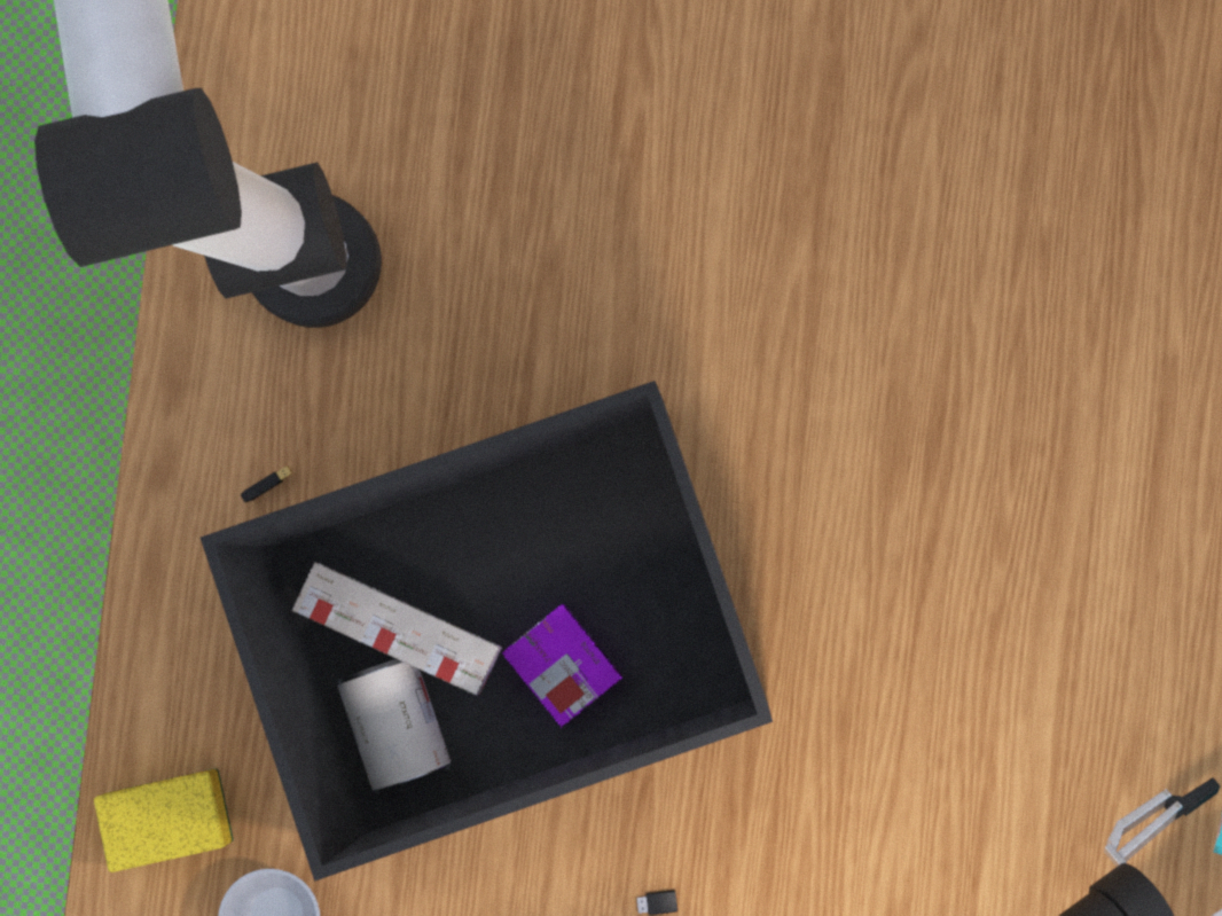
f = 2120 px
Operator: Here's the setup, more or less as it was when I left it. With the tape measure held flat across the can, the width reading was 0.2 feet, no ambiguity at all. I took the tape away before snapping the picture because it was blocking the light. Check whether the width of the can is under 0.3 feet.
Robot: Yes.
